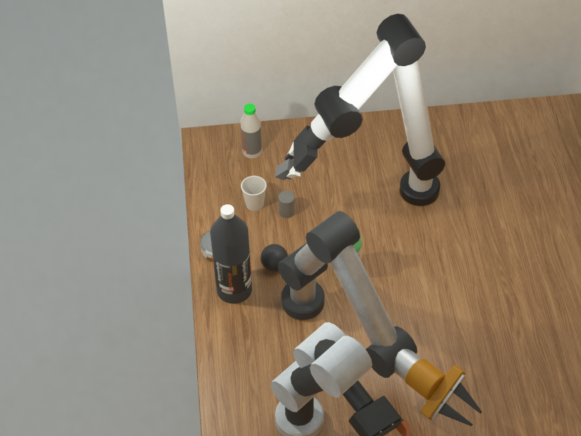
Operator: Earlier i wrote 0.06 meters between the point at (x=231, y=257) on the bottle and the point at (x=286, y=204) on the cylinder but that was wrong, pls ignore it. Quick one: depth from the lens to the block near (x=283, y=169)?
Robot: 2.63 meters.
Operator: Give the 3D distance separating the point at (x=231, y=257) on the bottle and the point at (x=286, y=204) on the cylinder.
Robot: 0.32 meters.
